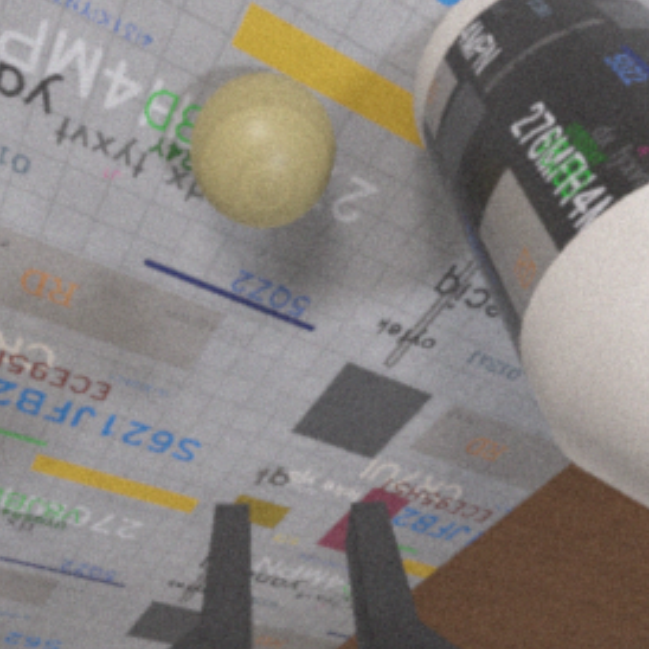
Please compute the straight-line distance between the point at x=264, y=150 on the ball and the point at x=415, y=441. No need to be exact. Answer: 7 inches
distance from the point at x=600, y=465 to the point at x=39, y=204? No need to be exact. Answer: 8 inches
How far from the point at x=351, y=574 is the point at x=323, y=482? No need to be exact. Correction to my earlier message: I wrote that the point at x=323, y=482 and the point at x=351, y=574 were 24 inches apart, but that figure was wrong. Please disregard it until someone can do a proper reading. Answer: 9 inches
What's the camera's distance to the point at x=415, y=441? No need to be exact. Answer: 14 inches
